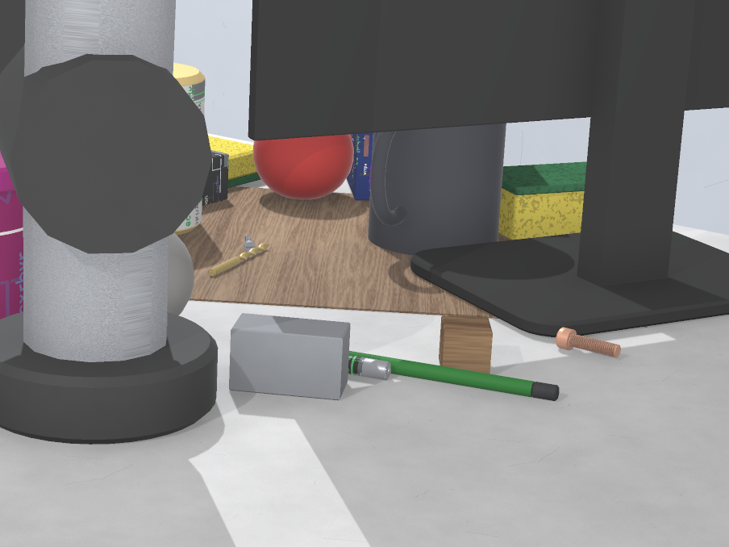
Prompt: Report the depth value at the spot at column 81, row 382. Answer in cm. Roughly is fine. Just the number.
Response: 90

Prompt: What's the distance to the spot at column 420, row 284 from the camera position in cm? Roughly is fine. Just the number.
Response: 120

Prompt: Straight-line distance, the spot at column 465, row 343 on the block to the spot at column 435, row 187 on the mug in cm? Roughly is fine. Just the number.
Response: 24

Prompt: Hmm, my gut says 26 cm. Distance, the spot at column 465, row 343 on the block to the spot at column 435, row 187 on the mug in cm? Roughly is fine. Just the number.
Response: 24

